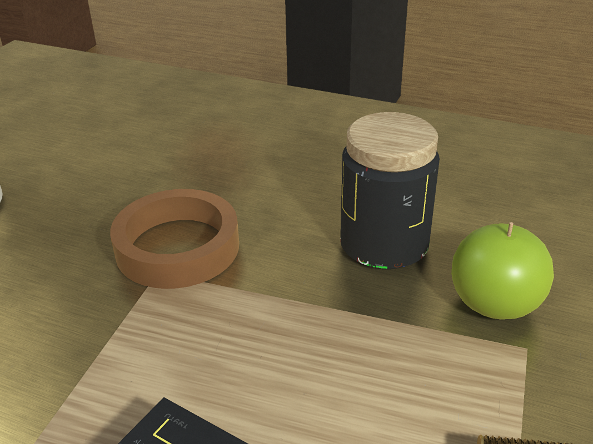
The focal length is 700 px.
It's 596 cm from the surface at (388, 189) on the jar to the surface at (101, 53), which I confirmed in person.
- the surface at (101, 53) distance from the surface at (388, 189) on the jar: 596 cm
